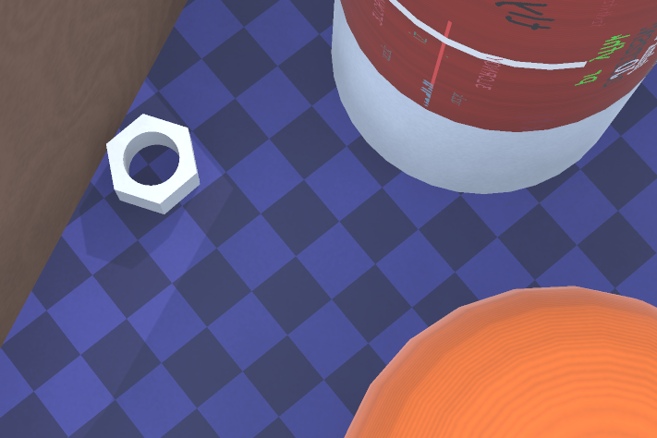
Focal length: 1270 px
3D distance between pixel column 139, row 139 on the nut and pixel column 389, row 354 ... 6 centimetres.
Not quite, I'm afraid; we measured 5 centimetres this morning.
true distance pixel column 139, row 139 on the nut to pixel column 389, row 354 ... 5 centimetres.
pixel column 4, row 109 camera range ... 15 centimetres.
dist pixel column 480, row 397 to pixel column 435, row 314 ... 5 centimetres.
